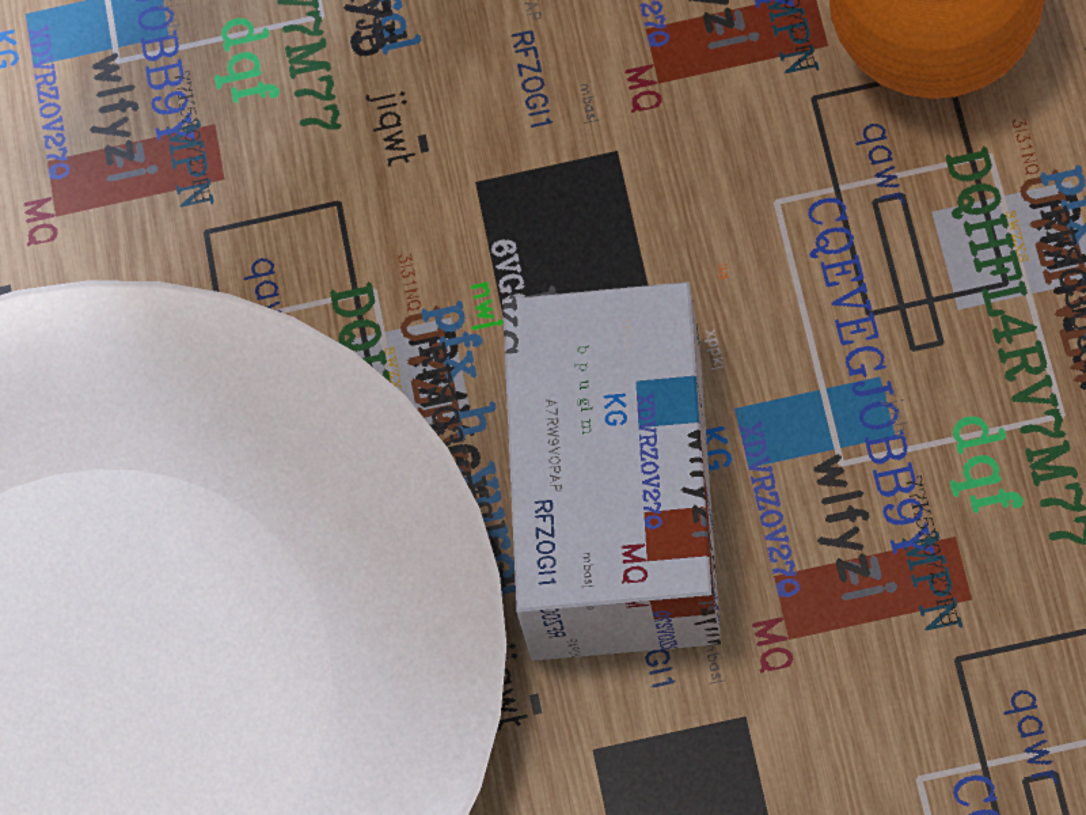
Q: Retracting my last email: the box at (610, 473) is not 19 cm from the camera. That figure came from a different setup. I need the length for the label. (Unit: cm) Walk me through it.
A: Distance from the camera ≈ 116.7 cm
Opposite edges: (595, 291), (620, 653)
Apparent size = √((620 - 595)² + (653 - 291)²) = 363 px
Focal length ≈ 3950 px
Physical size = distance from the camera · apparent size / focal length = 116.7 · 363 / 3950 = 10.7 cm
